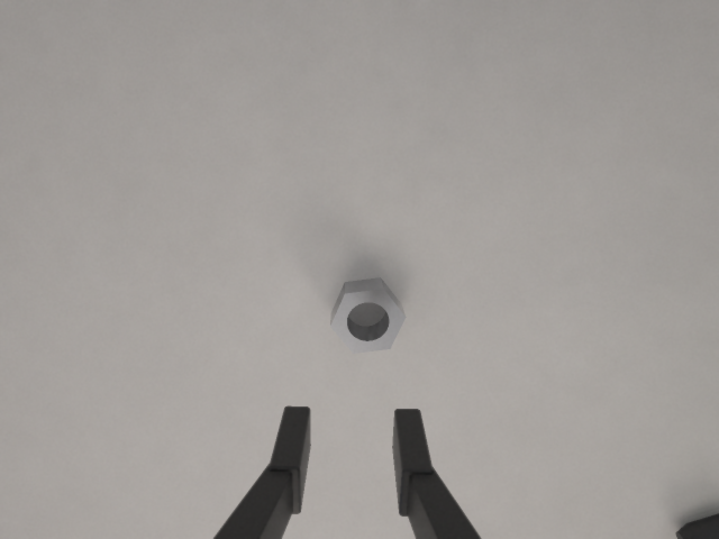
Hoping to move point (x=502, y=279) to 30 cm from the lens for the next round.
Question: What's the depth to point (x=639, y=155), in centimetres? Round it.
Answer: 17 cm.

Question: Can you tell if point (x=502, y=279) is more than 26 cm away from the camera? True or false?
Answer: False.

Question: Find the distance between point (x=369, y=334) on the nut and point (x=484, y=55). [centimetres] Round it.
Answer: 11 cm.

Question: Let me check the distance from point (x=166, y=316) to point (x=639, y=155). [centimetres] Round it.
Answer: 20 cm.

